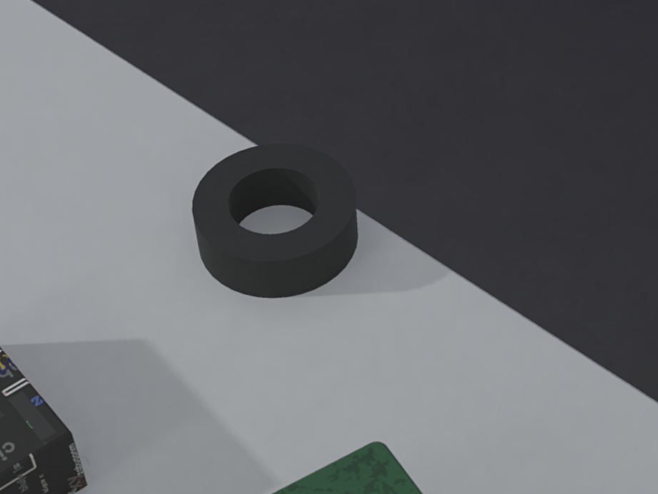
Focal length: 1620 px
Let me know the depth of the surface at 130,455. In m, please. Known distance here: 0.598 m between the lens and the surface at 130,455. 0.598 m
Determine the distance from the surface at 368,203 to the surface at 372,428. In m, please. 1.439 m
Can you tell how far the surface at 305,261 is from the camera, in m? 0.633 m
